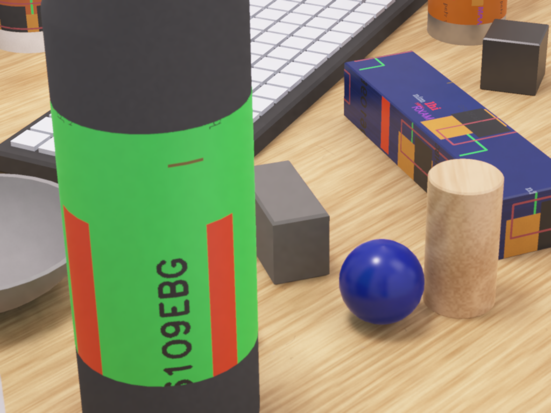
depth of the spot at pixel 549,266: 69.4 centimetres.
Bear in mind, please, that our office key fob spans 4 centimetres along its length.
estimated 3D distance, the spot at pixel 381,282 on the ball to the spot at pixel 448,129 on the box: 15.1 centimetres.
